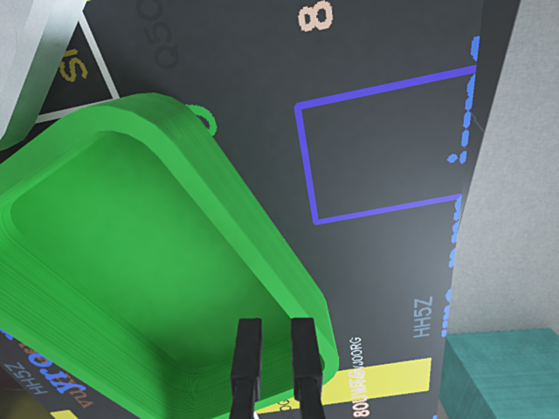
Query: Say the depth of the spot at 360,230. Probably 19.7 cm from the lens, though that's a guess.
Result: 16.1 cm.
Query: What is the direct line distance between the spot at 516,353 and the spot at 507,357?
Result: 4.3 cm.
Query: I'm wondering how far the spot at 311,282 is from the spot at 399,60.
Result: 12.2 cm.
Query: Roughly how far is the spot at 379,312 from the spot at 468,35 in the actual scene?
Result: 15.9 cm.
